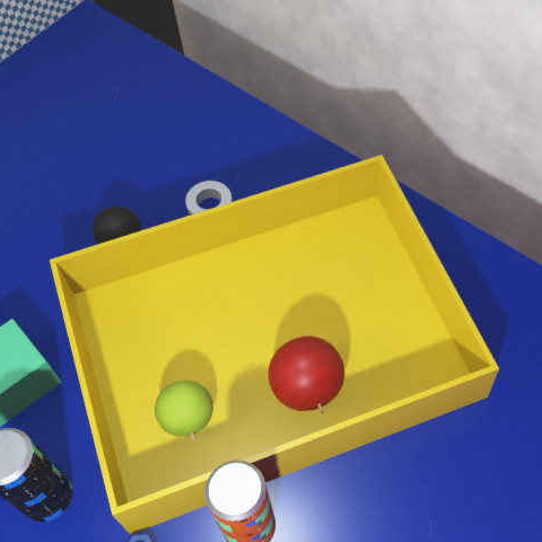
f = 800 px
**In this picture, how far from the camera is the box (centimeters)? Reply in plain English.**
It's about 83.8 centimeters away.

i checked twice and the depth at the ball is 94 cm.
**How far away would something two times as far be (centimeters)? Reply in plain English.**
Going by the figure you gave, it's 188 centimeters.

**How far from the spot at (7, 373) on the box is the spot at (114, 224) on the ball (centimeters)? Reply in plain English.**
I get 20.8 centimeters.

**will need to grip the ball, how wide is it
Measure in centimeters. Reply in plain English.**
5.1 centimeters wide.

